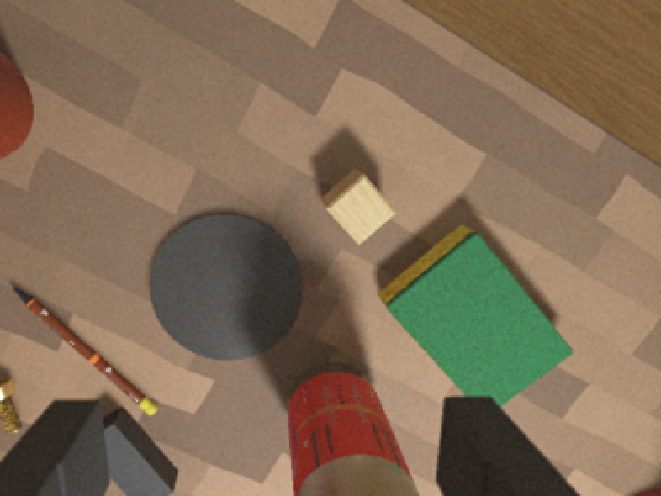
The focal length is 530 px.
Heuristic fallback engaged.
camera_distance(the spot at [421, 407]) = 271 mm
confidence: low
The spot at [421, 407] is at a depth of 362 mm.
